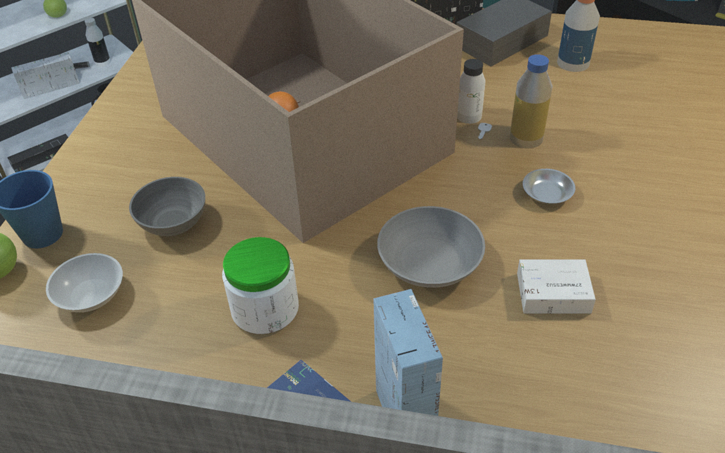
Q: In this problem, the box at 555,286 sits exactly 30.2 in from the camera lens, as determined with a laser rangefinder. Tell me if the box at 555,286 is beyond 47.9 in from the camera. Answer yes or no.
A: No.
